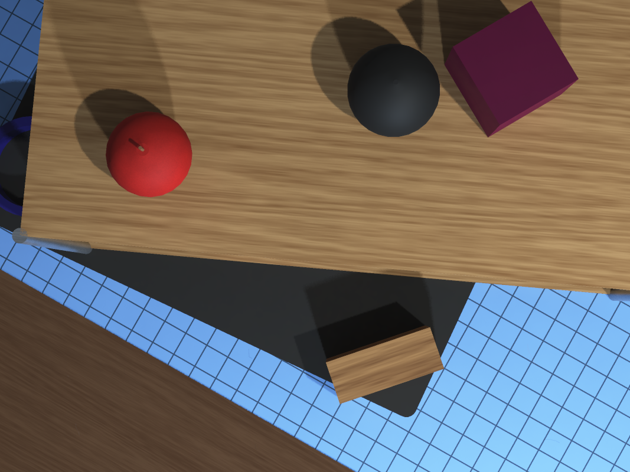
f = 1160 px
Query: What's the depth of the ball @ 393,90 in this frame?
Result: about 800 millimetres
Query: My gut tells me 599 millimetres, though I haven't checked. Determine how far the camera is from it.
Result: about 800 millimetres
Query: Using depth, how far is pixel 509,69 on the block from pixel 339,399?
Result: about 362 millimetres
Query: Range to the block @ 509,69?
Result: about 802 millimetres
